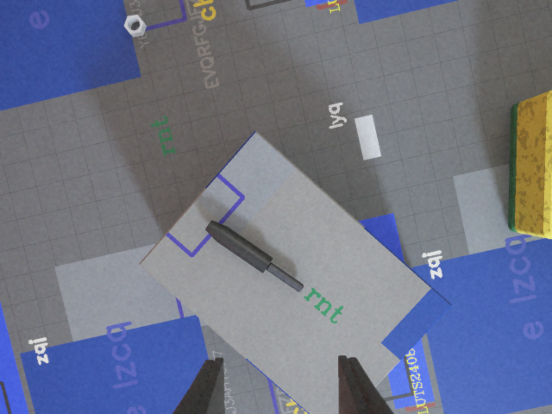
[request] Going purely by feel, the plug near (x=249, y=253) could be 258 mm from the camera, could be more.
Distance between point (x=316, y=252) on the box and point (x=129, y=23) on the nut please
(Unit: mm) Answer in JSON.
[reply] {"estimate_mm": 164}
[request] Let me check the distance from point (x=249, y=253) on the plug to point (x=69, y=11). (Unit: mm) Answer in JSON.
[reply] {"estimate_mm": 177}
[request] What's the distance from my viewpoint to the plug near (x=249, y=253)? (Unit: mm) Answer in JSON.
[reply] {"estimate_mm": 179}
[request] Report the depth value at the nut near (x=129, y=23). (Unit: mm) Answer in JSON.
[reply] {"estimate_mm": 234}
